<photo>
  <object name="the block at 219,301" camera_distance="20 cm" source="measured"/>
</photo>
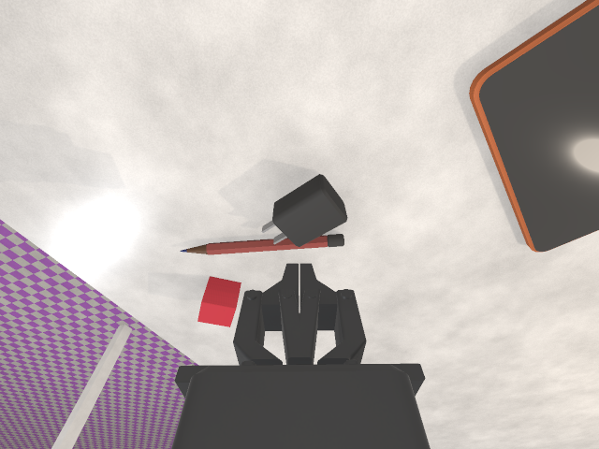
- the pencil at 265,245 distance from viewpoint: 18.7 cm
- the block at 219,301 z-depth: 20 cm
